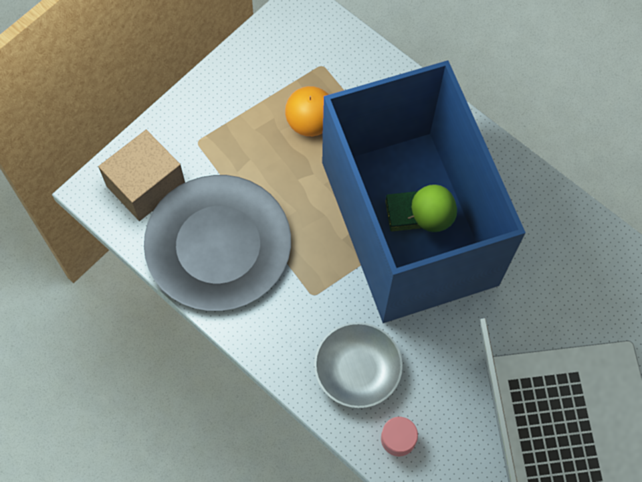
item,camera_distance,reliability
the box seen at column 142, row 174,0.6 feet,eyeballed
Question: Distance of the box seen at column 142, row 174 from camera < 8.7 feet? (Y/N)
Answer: Y

